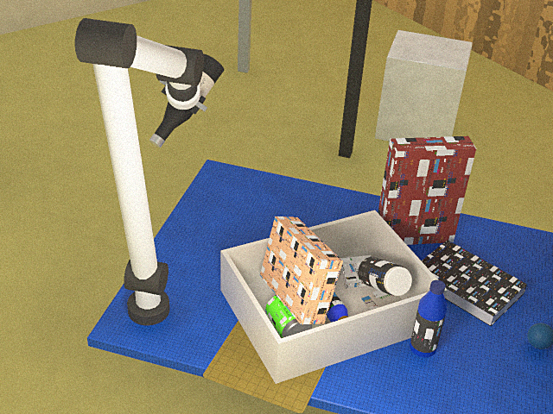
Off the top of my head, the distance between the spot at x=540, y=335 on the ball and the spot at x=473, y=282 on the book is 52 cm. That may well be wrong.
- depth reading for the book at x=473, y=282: 182 cm
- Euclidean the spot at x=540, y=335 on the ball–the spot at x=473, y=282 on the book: 21 cm
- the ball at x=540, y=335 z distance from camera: 167 cm
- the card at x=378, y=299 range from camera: 179 cm
